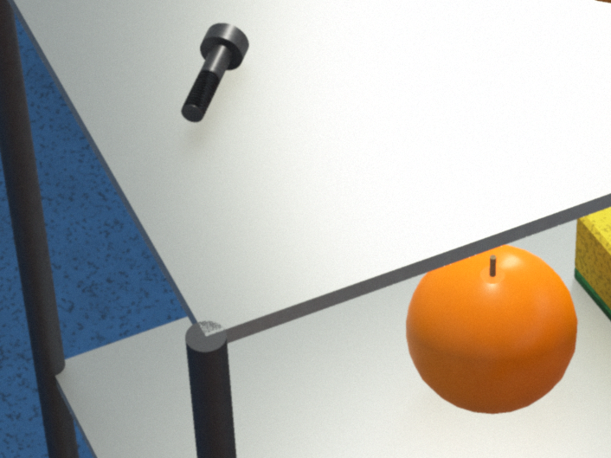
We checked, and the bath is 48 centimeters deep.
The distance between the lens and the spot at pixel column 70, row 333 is 297 centimeters.
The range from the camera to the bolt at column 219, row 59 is 94 centimeters.
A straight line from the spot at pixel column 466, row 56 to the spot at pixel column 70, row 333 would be 205 centimeters long.
